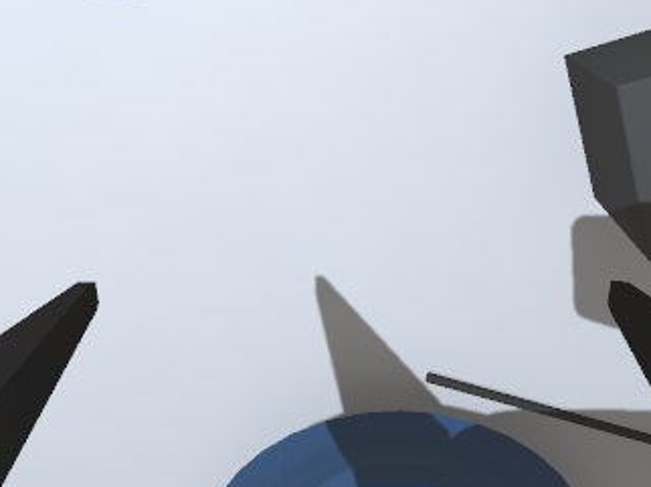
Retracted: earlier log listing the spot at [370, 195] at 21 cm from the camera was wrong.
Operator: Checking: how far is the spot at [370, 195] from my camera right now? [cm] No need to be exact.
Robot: 24 cm
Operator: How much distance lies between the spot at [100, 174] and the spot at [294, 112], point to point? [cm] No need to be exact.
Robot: 7 cm
